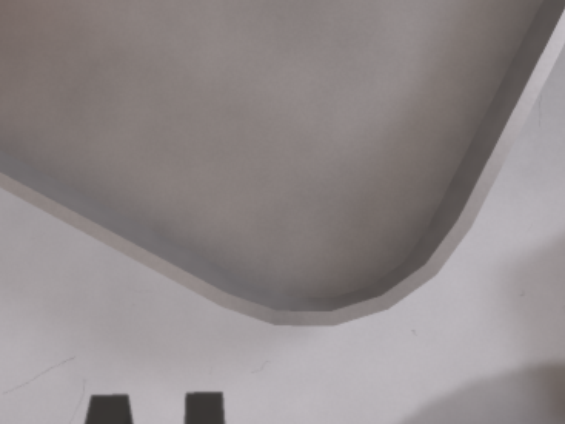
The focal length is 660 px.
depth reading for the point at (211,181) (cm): 20.7
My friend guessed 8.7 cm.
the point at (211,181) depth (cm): 20.7
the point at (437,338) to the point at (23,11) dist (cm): 16.9
